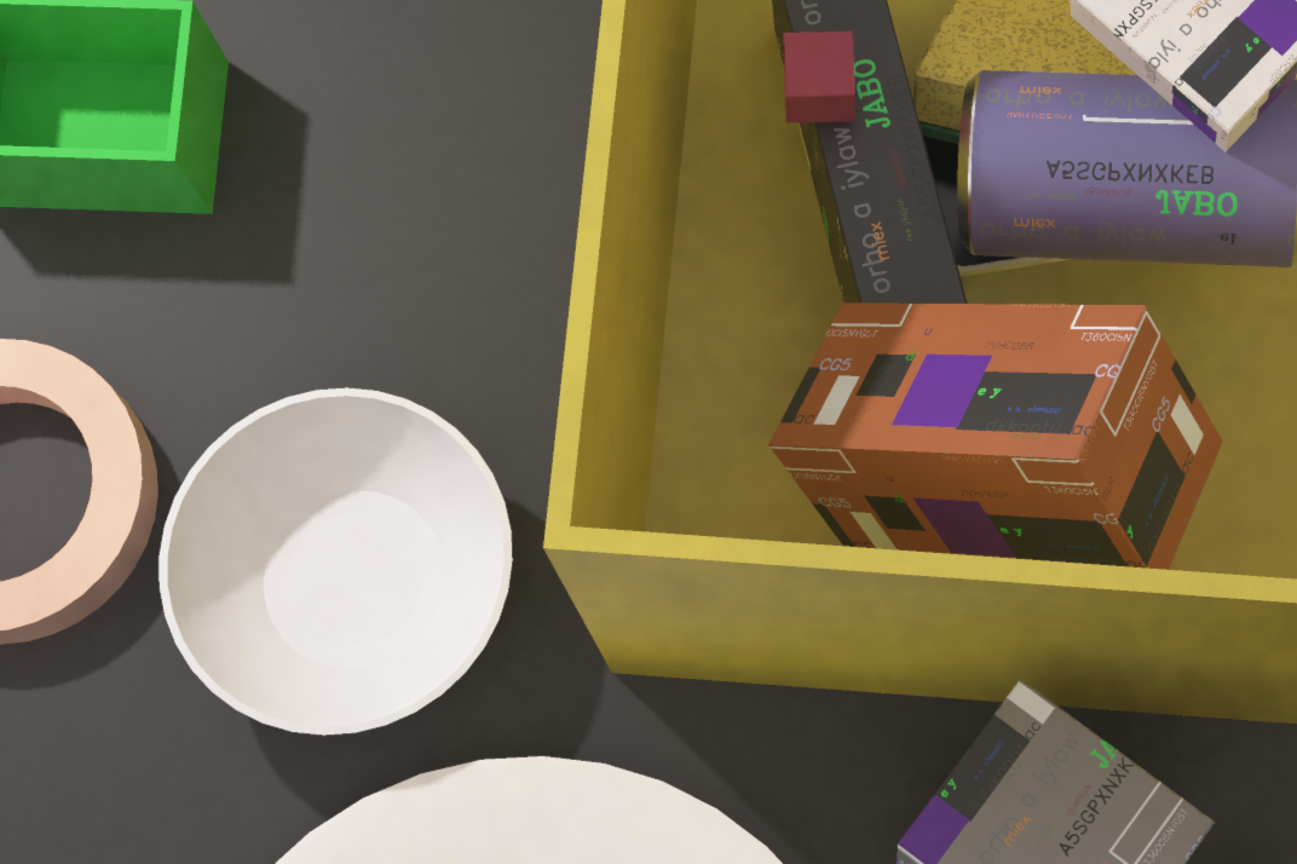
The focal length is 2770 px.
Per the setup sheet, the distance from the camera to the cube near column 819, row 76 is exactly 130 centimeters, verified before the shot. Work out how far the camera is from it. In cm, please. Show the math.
Distance = 130.0 cm (as stated)
So the depth is 130.0 cm.
